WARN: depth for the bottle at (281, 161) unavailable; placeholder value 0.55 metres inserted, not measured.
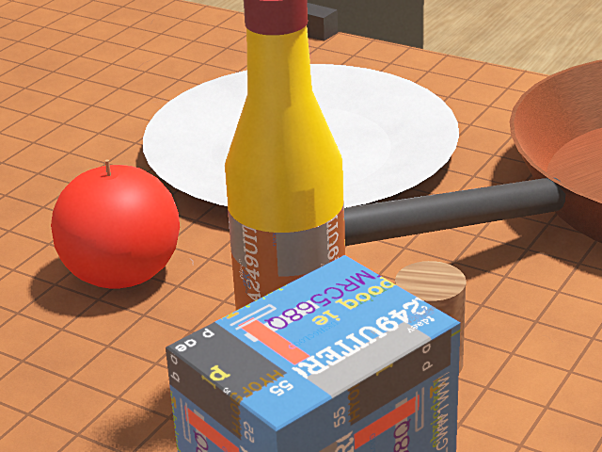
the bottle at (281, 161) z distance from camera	0.632 metres
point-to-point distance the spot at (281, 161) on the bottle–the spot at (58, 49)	0.553 metres
